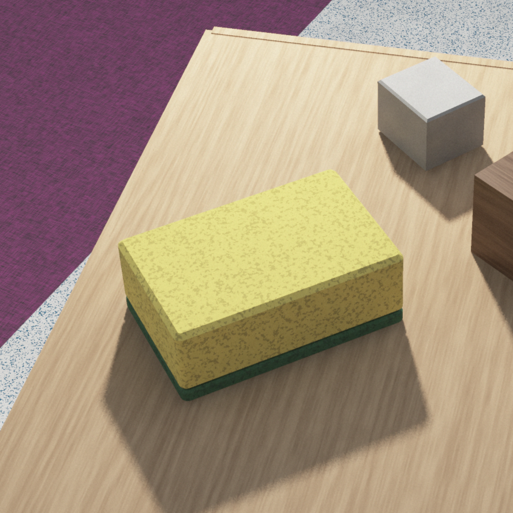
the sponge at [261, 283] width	2.7 in
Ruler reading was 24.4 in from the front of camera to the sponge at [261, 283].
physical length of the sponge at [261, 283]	4.2 in
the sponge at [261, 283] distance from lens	24.4 in
